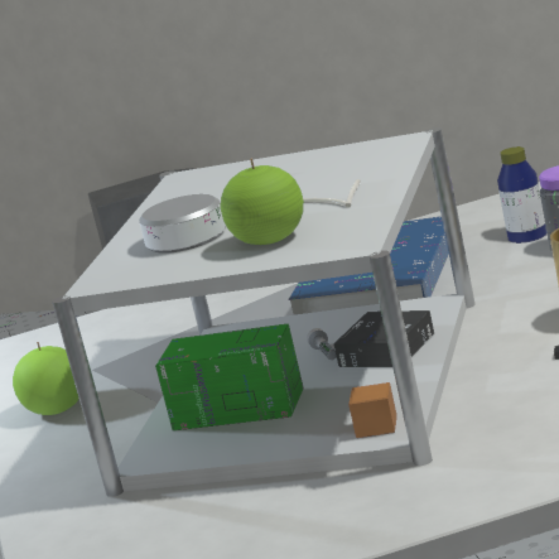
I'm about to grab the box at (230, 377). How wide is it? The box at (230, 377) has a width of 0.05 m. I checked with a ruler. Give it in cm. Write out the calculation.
Physical span = 5.0 cm (as stated)
No estimate is needed, so the answer is 5.0 cm.
